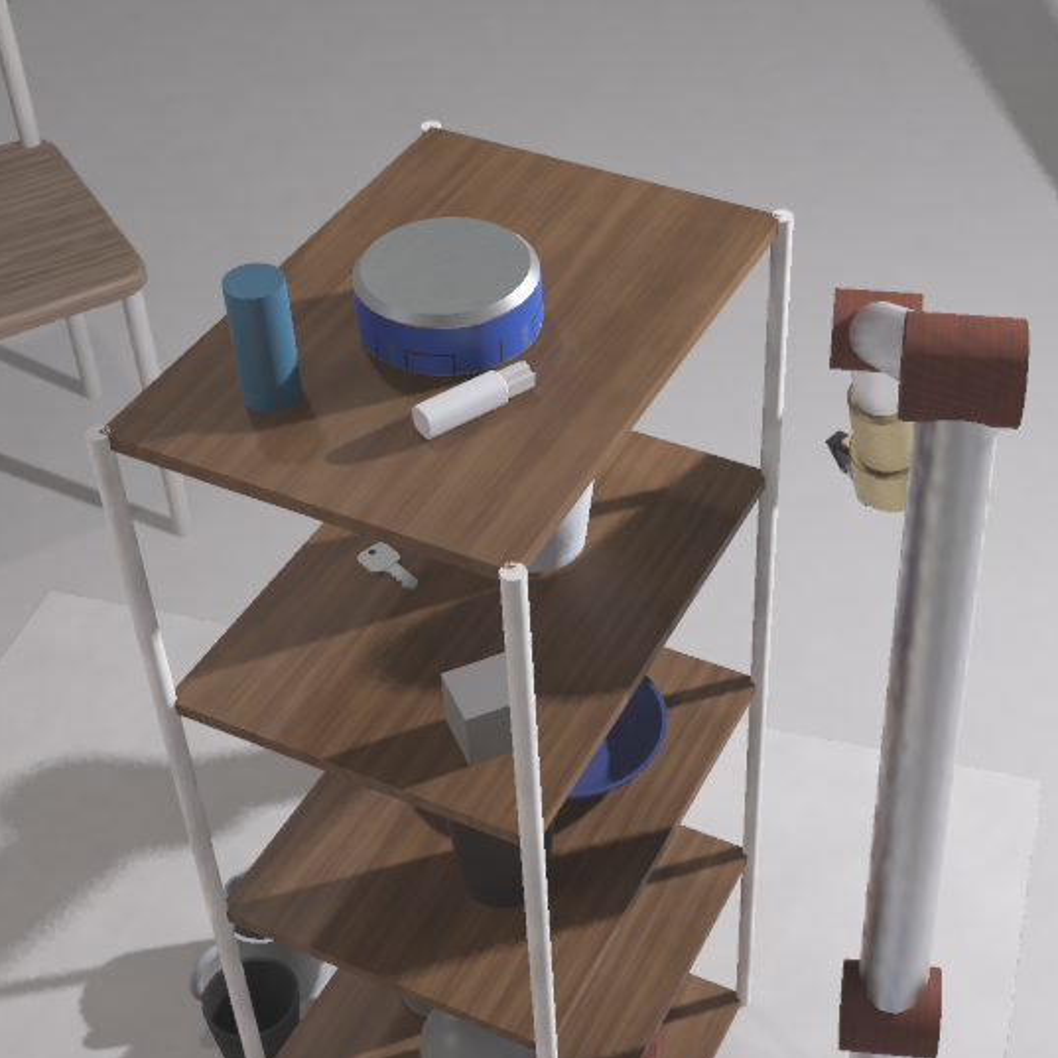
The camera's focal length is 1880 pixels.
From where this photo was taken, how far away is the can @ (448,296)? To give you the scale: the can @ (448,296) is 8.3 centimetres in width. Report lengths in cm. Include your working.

Physical span = 8.3 cm, as given
Edge pixels: (355, 297), (540, 297)
Span in the image = 540 − 355 = 185 px
Depth = focal length × physical span ÷ span in the image = 1880 × 8.3 ÷ 185 = 84.3 cm
